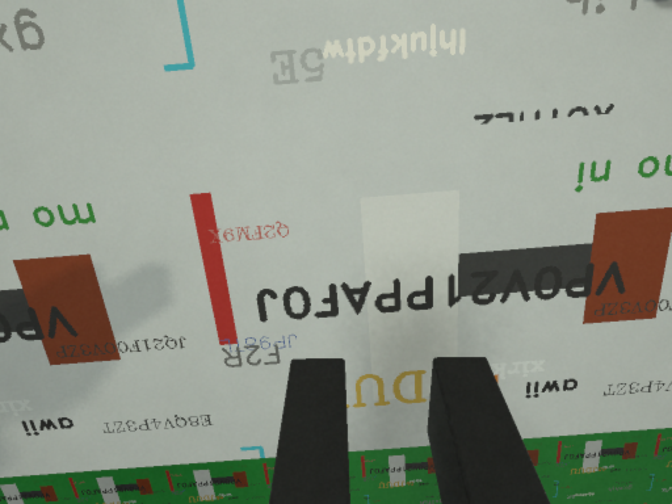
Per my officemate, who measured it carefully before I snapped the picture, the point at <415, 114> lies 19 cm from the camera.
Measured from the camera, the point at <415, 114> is 19 cm away.
